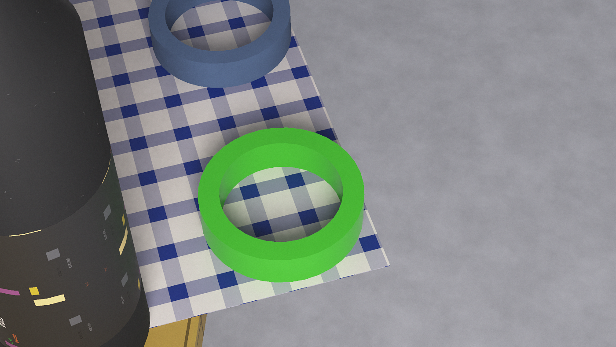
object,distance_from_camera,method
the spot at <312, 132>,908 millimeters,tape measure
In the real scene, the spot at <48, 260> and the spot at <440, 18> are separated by 2116 millimeters, point to point.
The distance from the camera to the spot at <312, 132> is 908 millimeters.
